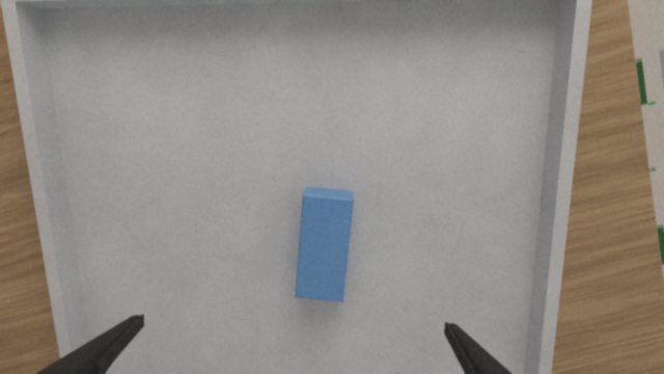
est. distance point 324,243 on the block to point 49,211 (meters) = 0.17
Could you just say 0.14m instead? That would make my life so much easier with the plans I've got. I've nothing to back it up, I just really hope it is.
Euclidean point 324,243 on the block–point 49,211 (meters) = 0.17
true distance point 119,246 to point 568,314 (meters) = 0.3
